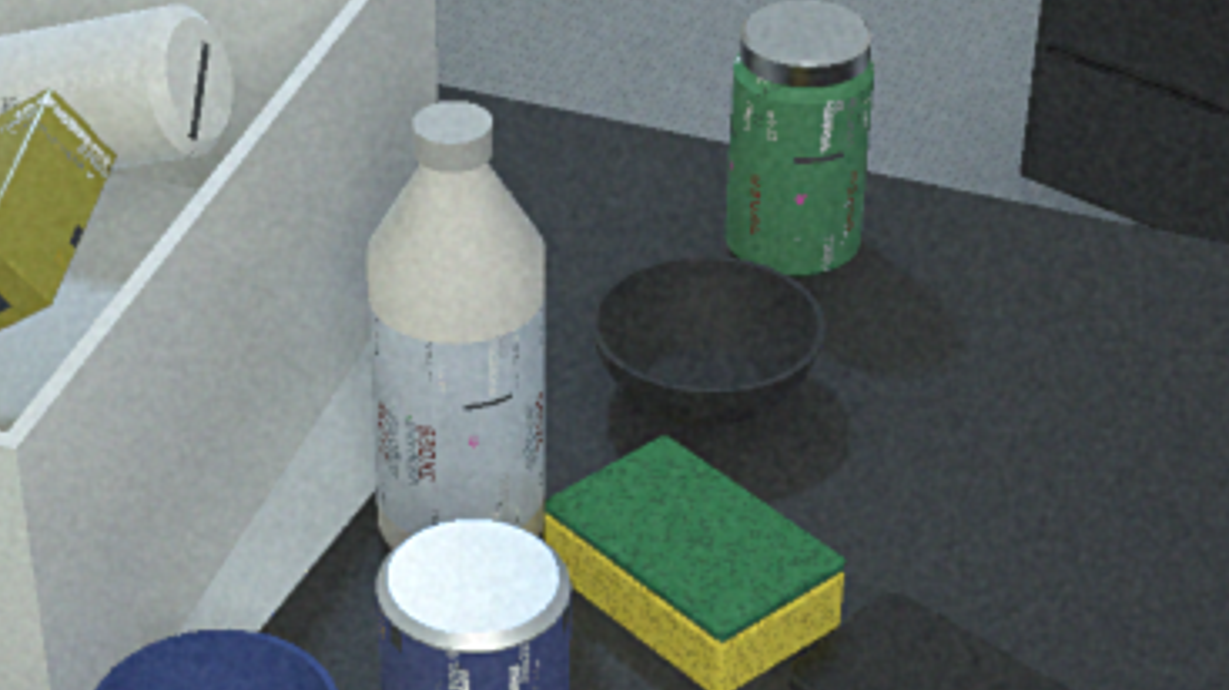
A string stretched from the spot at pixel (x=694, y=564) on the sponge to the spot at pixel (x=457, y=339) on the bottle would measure 5 inches.
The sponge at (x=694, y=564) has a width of 3 inches.
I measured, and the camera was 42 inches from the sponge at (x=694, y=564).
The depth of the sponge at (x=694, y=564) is 42 inches.
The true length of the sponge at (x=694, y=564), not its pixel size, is 4 inches.
